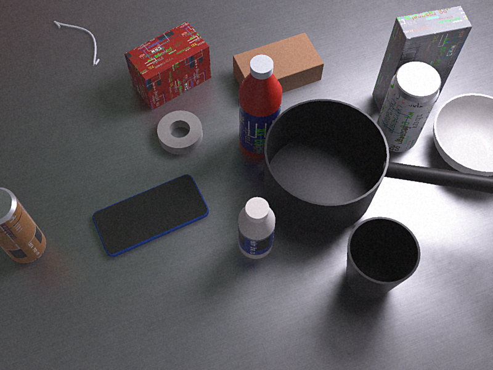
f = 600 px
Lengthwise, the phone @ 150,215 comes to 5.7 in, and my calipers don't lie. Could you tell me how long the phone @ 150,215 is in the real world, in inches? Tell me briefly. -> 5.7 in end to end.
